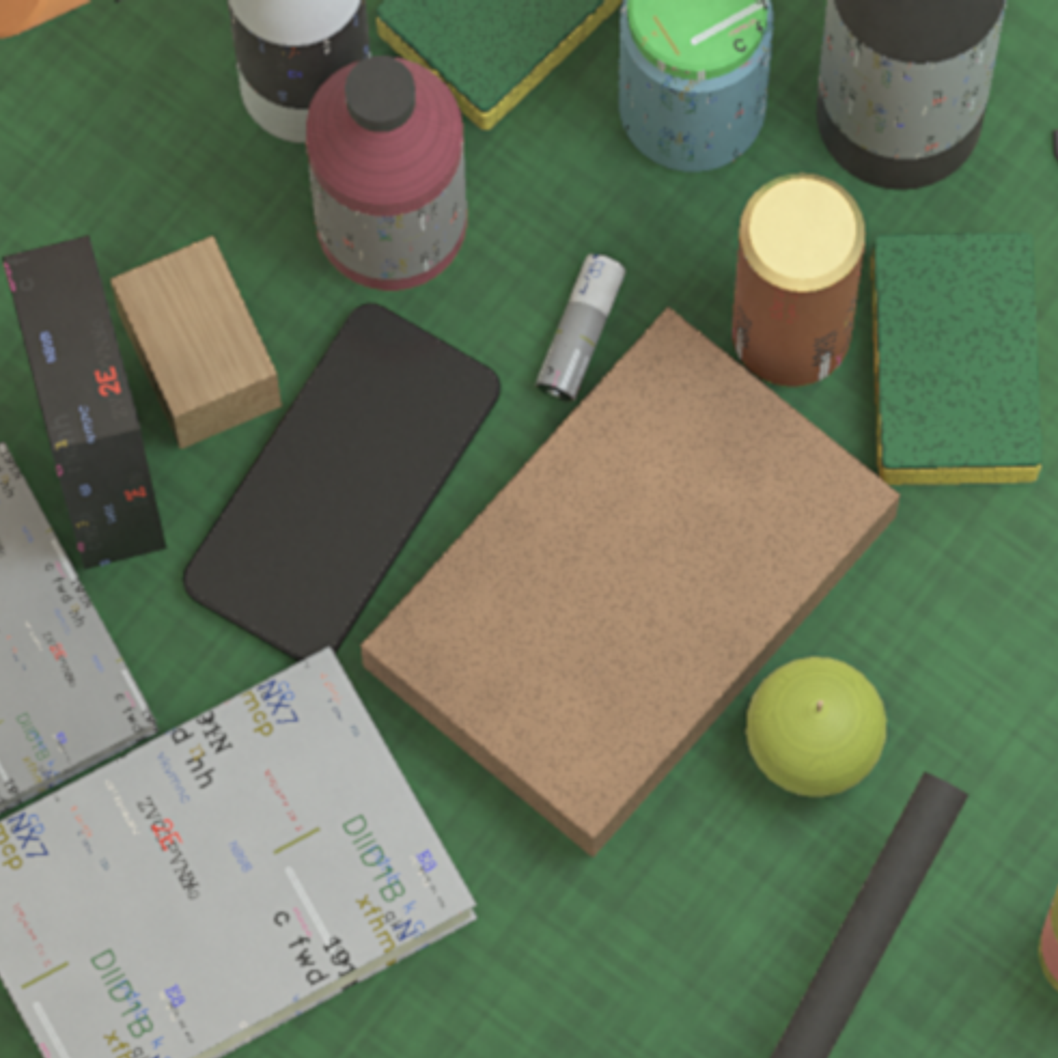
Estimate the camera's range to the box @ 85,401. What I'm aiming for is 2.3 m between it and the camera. It's 2.39 m away.
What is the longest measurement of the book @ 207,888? 0.19 m or so.
